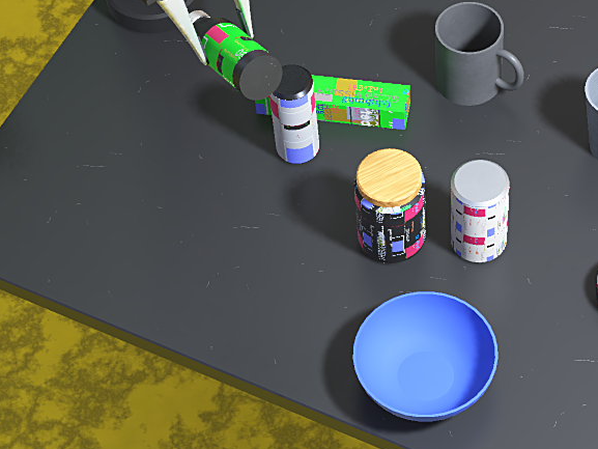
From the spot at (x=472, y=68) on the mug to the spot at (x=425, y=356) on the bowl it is 0.4 m.
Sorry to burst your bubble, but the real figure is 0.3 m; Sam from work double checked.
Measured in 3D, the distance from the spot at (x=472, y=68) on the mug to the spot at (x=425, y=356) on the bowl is 0.3 m.
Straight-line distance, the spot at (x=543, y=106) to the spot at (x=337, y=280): 0.3 m.
